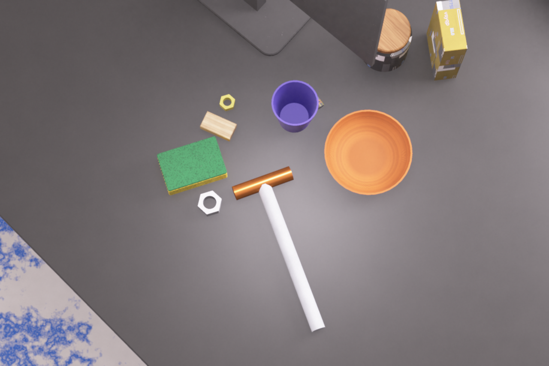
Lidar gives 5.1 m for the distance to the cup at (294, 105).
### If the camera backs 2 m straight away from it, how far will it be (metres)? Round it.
Going by the figure you gave, it's 7.1 m.

